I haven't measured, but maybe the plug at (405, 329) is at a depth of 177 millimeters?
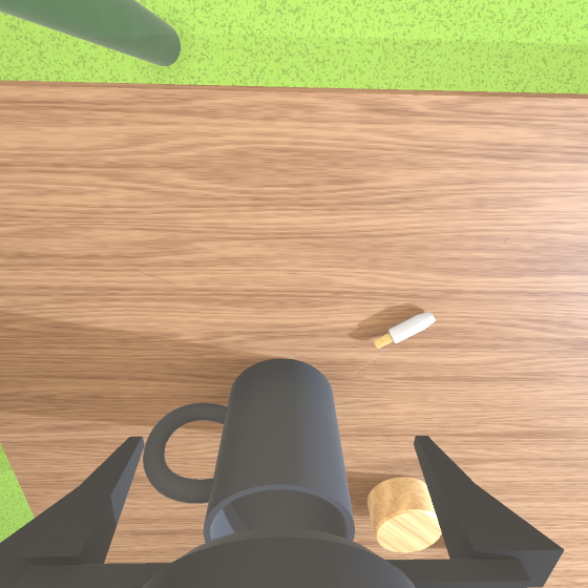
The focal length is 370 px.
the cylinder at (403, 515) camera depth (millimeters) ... 251
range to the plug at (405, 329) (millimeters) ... 209
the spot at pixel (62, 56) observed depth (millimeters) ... 890
